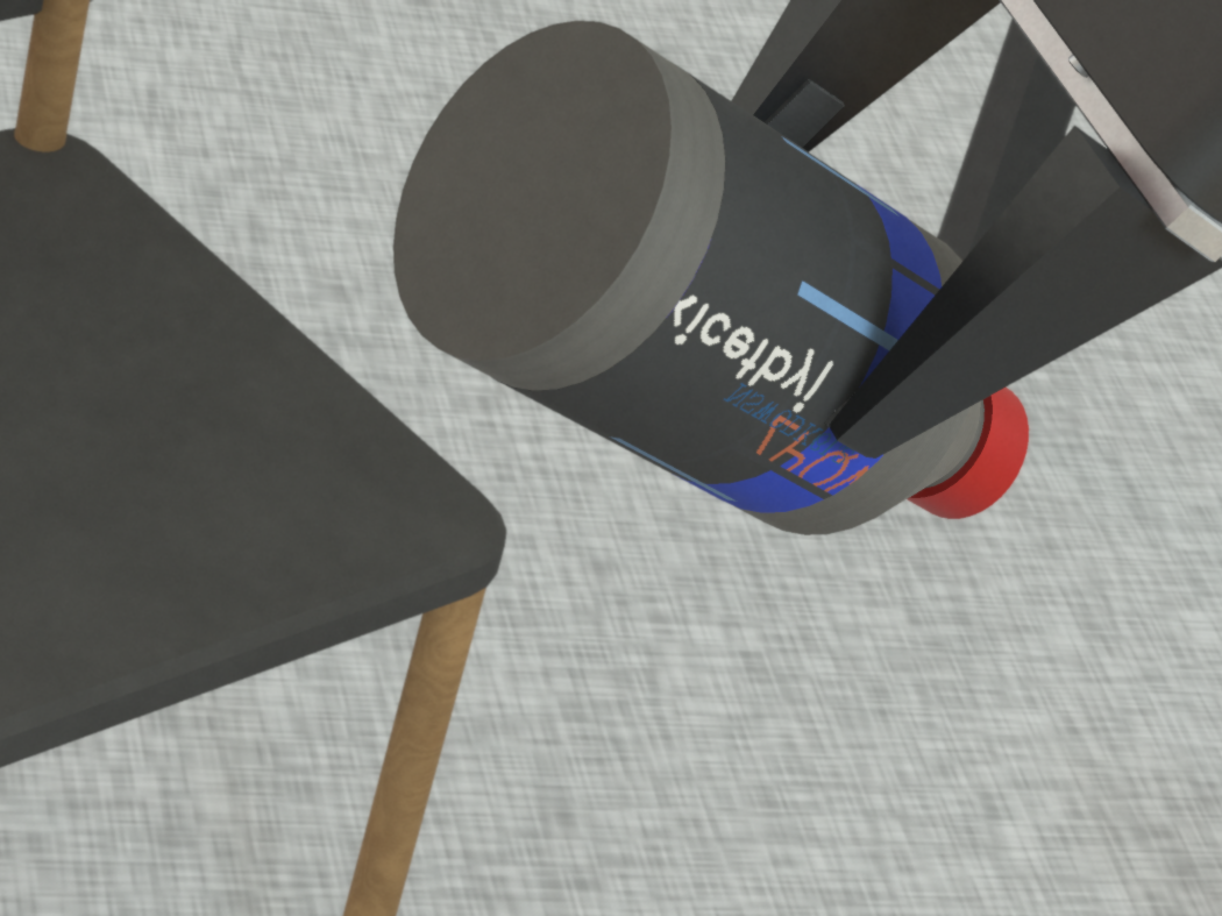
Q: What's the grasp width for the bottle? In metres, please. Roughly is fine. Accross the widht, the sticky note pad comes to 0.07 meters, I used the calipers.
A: 0.06
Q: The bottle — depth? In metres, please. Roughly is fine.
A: 0.62
